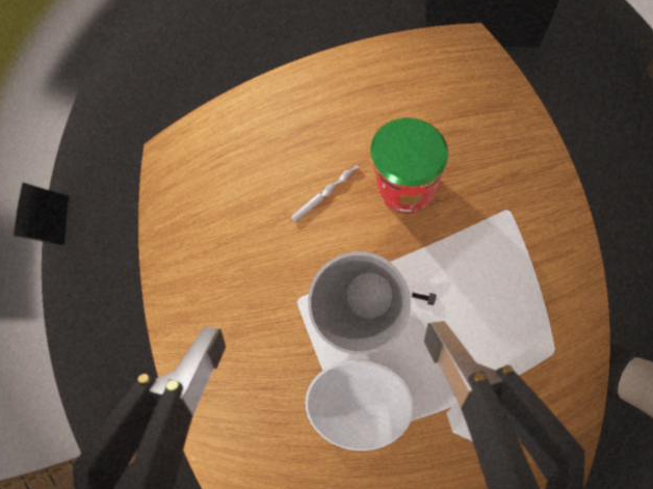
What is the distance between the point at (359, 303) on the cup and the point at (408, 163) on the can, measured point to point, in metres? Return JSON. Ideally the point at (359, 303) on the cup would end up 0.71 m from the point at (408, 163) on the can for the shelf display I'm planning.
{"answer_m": 0.18}
